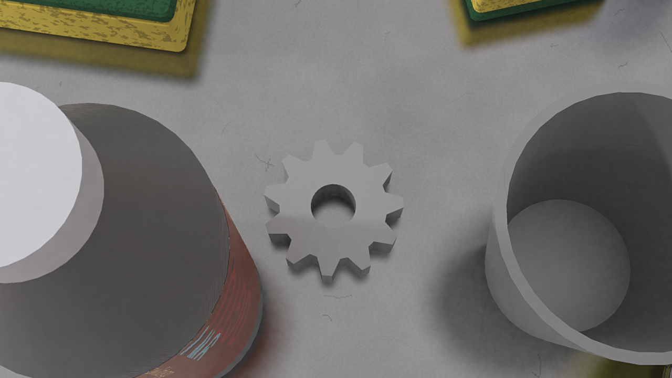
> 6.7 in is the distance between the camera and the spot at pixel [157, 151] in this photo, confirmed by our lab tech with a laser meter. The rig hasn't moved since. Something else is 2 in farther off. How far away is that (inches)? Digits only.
8.7
